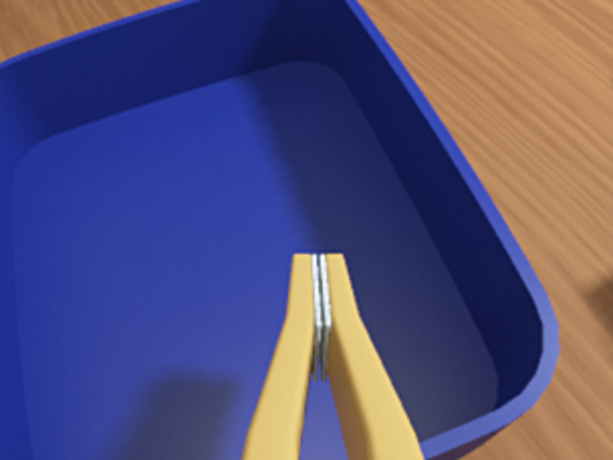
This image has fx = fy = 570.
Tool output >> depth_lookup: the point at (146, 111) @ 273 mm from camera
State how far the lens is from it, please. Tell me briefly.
273 mm.

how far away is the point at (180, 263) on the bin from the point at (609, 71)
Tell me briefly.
I get 249 mm.

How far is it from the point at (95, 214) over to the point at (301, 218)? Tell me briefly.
I get 93 mm.

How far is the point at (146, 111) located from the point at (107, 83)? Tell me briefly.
Straight line: 26 mm.

